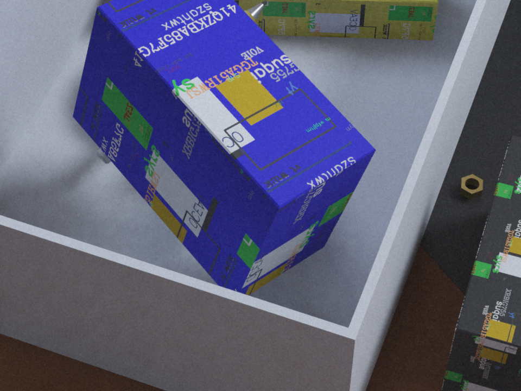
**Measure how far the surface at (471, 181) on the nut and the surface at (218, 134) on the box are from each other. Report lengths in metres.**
0.225 m

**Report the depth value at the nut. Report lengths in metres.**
0.821 m

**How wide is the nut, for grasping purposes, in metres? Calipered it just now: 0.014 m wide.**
0.014 m

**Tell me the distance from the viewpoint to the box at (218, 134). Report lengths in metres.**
0.683 m

